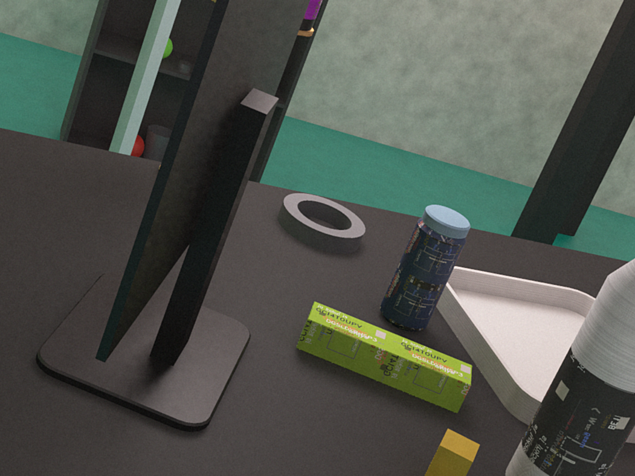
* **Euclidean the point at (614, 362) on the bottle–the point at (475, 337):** 32.1cm
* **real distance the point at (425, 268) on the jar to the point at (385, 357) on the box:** 14.7cm
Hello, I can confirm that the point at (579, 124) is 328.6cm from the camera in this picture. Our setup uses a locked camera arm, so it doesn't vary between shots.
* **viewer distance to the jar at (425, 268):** 146.2cm
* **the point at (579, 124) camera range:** 328.6cm
